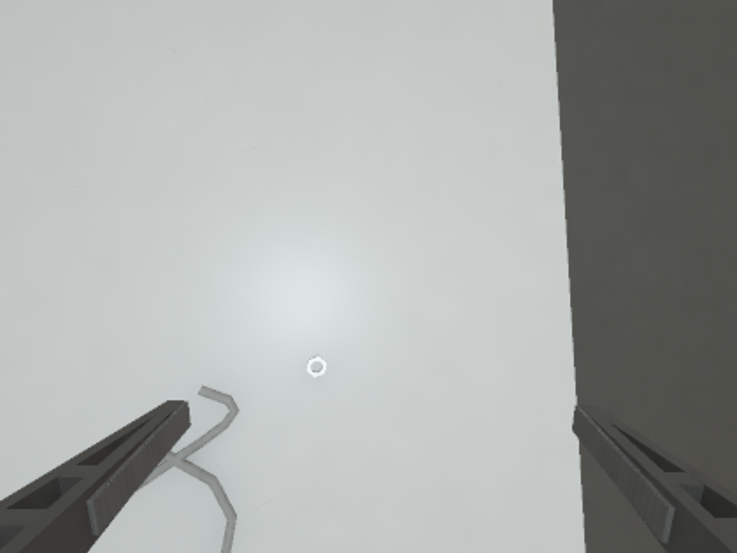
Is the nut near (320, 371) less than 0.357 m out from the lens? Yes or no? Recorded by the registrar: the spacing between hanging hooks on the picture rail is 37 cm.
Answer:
Yes
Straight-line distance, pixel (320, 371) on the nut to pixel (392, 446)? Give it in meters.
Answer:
0.063 m
